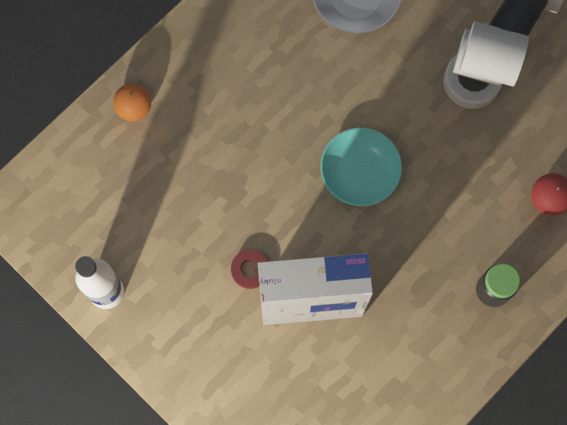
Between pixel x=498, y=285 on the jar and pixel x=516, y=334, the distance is 0.4ft.
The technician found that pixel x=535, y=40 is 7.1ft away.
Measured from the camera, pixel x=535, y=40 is 7.1ft away.
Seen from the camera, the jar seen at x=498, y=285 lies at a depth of 6.4ft.
